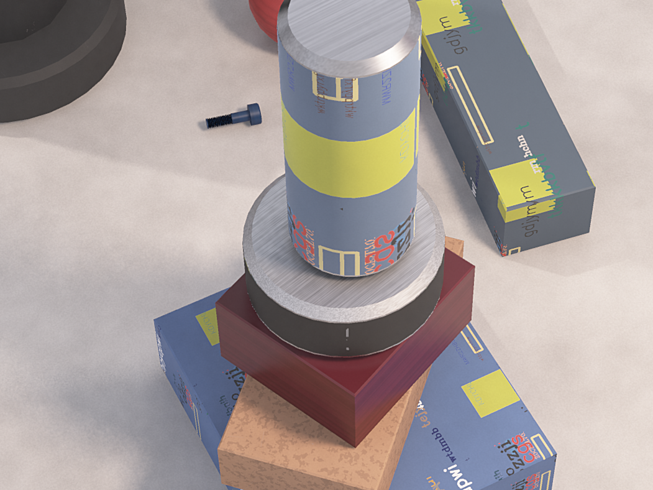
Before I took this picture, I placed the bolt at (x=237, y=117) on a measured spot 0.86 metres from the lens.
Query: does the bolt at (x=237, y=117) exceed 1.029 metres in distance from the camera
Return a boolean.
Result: false
